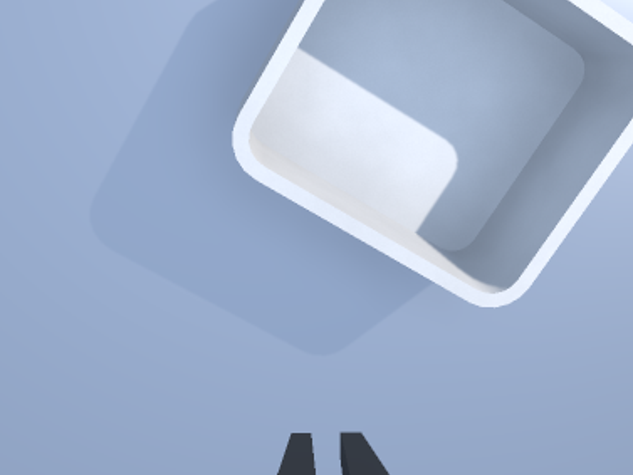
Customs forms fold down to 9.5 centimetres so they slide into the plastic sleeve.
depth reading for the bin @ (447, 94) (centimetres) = 31
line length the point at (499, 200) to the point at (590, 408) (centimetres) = 13
